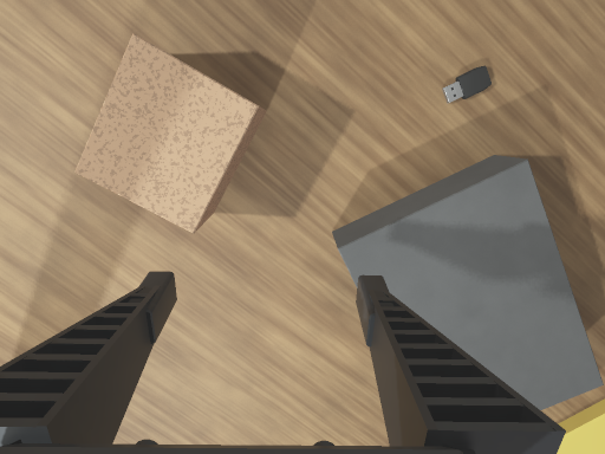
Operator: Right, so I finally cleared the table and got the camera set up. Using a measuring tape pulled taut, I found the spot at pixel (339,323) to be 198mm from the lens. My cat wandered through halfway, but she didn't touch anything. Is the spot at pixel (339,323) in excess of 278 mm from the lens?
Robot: no
